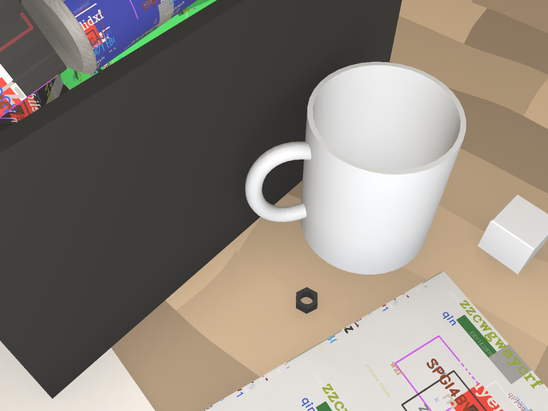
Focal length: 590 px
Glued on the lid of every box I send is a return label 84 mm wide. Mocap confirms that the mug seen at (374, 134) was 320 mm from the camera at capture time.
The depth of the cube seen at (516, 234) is 293 mm.
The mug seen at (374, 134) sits 320 mm from the camera.
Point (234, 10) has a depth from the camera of 211 mm.
